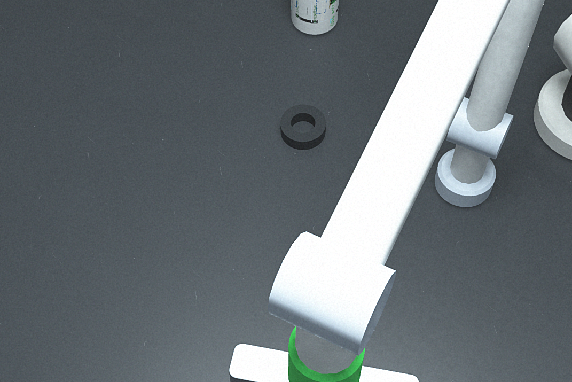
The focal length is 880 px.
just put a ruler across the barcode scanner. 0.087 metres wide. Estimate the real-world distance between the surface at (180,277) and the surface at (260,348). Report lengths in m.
0.431
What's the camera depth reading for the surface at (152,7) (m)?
1.273
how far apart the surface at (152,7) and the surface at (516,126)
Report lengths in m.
0.54
